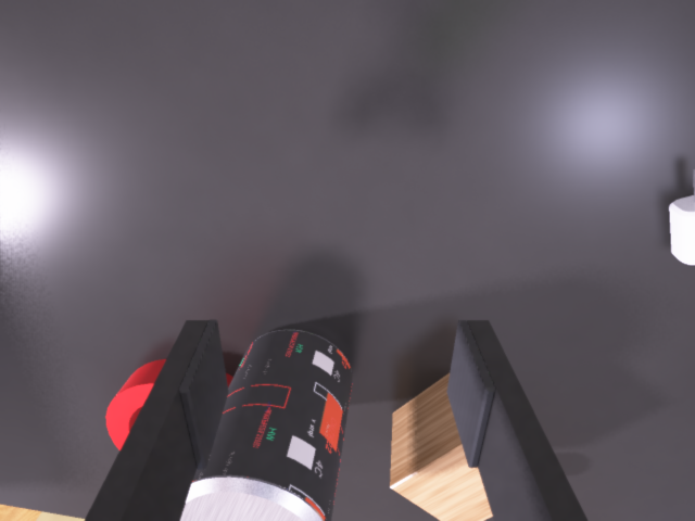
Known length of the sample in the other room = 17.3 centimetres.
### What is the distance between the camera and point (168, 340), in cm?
30

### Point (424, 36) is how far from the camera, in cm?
19.4

